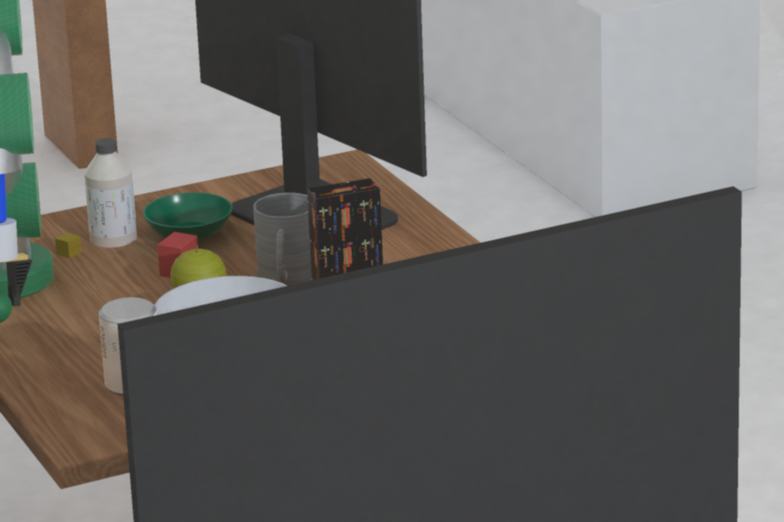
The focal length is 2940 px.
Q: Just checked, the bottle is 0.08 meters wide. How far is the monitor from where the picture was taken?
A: approximately 4.96 meters
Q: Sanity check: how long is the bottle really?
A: approximately 0.19 meters
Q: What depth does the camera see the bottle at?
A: approximately 4.98 meters
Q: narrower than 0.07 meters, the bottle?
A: no
